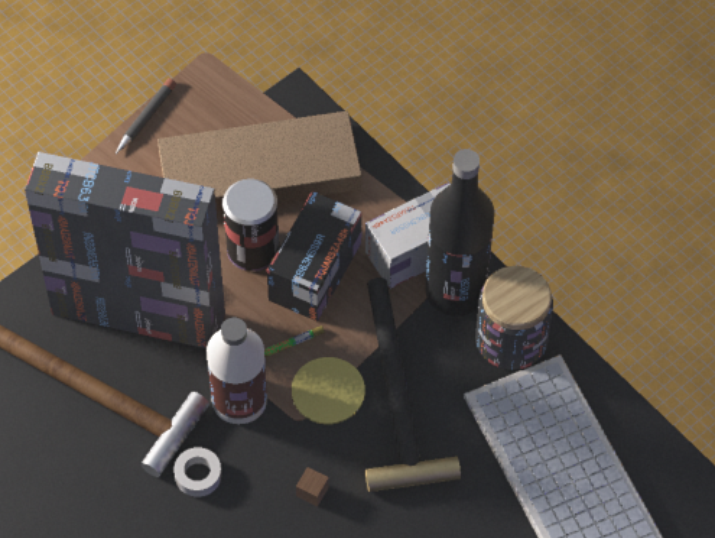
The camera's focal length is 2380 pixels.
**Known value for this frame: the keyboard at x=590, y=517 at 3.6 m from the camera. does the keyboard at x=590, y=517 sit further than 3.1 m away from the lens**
Yes

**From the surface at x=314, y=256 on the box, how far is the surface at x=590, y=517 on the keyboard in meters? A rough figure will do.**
Approximately 0.6 m

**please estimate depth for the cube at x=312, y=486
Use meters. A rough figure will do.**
Approximately 3.6 m

